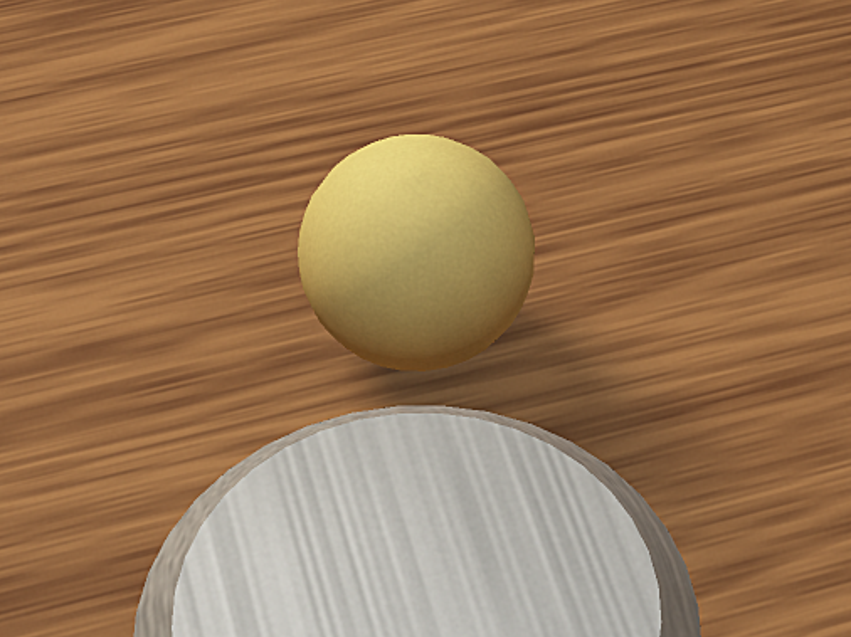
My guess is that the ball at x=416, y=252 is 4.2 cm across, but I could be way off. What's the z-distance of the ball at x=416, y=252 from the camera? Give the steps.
Physical size: about 3.9 cm
Edges: (298, 252), (533, 252)
Apparent size = 533 - 298 = 235 px
Focal length: about 2380 px
Depth = focal length * physical size / apparent size = 2380 * 3.9 / 235 = 39.5 cm
